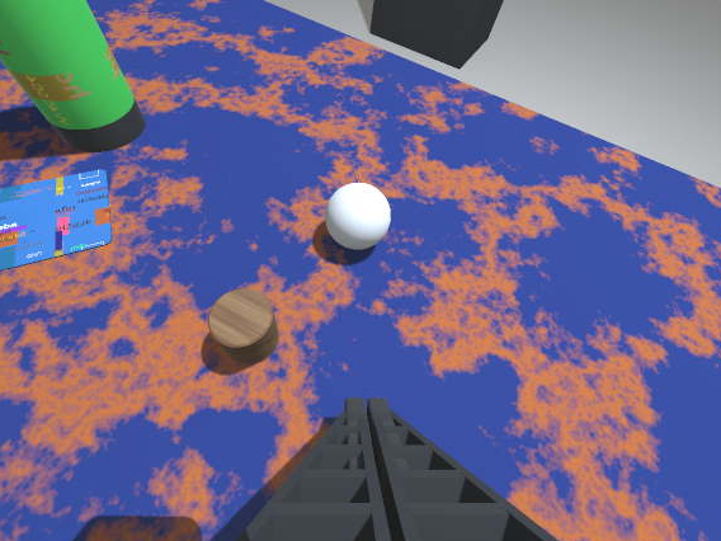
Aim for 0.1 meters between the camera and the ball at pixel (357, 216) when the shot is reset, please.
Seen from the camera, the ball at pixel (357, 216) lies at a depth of 0.141 meters.
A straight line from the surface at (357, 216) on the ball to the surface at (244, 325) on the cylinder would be 0.066 meters long.
